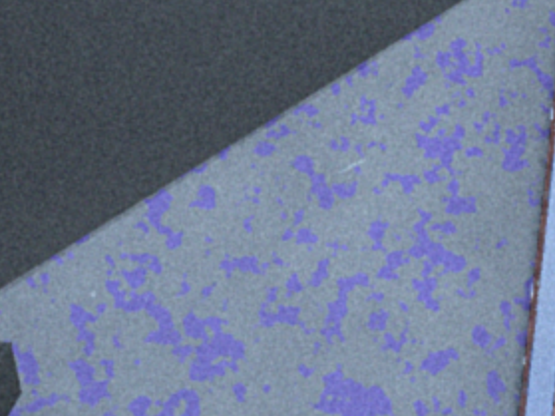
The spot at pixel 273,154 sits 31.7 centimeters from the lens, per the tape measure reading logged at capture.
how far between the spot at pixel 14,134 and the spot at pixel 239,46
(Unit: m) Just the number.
0.383
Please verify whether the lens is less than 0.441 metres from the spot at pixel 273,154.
Yep.
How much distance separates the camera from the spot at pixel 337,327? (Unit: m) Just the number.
0.3
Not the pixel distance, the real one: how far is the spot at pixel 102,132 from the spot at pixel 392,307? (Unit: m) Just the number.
1.123
